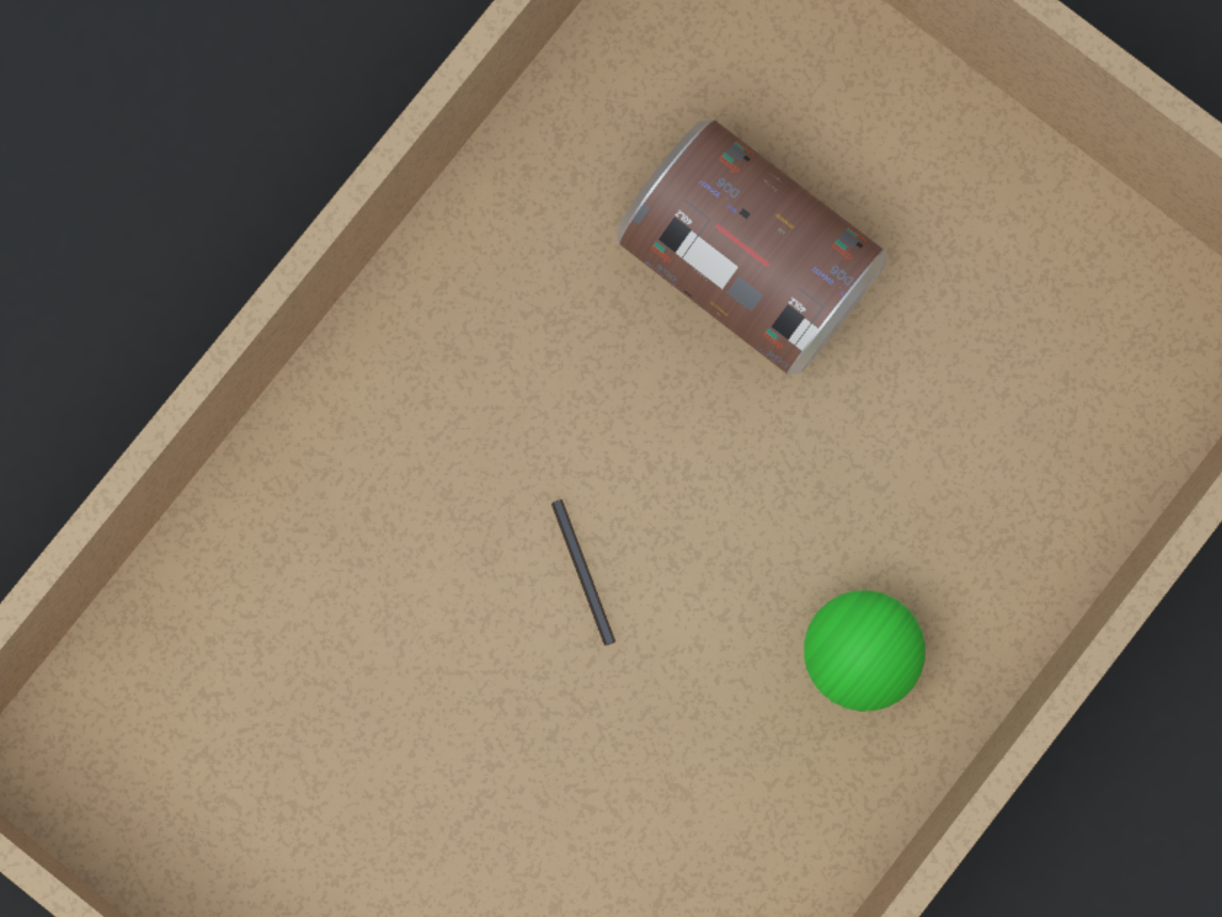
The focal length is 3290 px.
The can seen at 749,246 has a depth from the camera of 1.52 m.
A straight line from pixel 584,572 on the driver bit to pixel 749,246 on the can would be 0.18 m long.
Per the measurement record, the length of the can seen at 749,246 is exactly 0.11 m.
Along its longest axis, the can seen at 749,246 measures 0.11 m.
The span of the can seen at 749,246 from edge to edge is 0.07 m.
